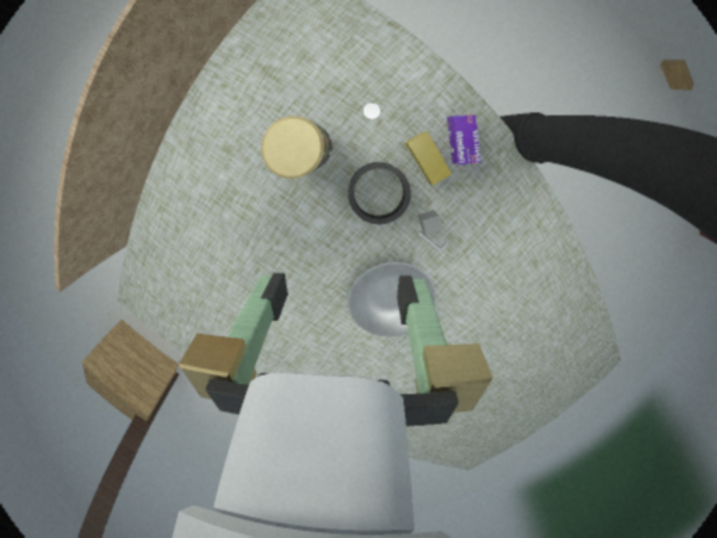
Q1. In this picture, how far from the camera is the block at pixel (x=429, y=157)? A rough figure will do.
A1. ~35 cm

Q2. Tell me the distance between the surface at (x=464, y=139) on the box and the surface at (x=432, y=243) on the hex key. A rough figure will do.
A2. ~18 cm

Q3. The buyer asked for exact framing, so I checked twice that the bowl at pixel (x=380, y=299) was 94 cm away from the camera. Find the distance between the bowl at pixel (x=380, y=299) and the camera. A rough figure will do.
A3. 94 cm

